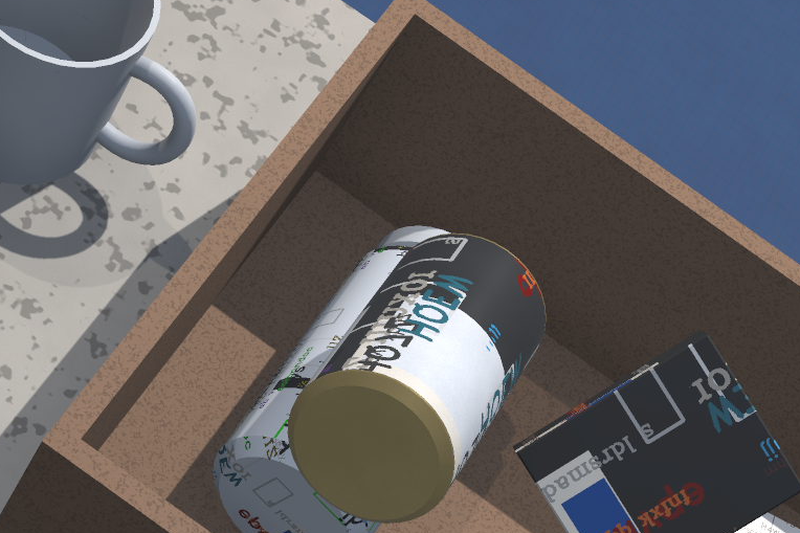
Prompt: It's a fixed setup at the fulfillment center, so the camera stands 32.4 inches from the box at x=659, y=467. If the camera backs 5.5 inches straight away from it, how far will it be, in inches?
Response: Going by the figure you gave, it's 37.9 inches.

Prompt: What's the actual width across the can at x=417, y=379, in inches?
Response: 2 inches wide.

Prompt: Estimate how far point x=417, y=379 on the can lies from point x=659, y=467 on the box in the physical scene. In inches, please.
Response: Straight line: 3.7 inches.

